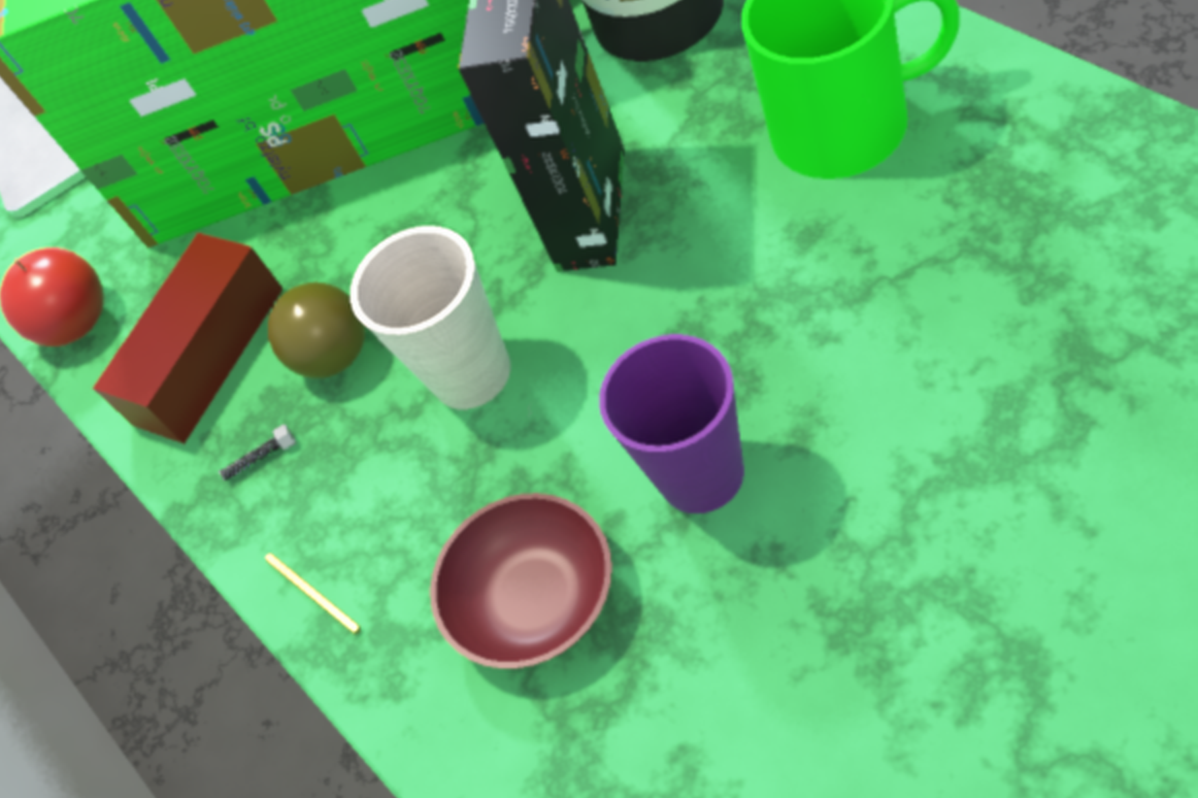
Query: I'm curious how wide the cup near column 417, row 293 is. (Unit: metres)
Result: 0.061 m, roughly.
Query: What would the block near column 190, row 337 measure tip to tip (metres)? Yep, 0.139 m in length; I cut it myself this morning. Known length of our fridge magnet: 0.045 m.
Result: It's 0.139 m long.
